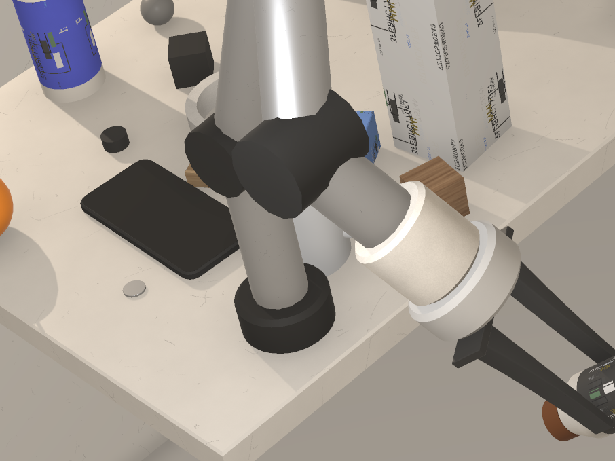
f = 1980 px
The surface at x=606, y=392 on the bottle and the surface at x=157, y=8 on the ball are 737mm apart.
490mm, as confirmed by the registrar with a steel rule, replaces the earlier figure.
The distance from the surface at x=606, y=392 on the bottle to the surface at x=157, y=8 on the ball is 490mm.
